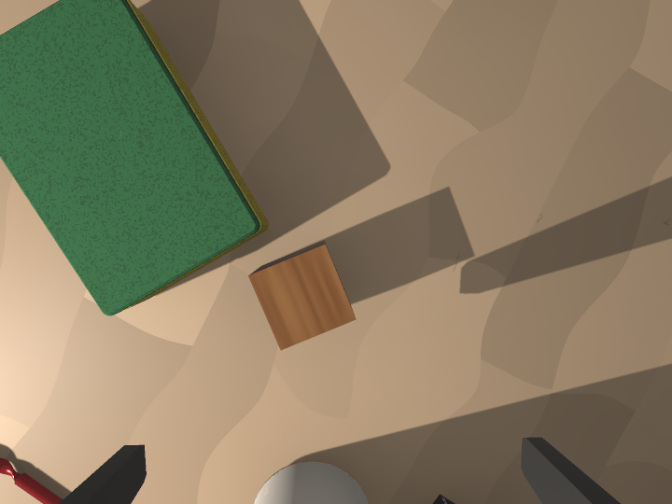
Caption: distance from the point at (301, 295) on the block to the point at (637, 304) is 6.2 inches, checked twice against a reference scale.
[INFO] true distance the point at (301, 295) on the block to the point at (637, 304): 6.2 inches.
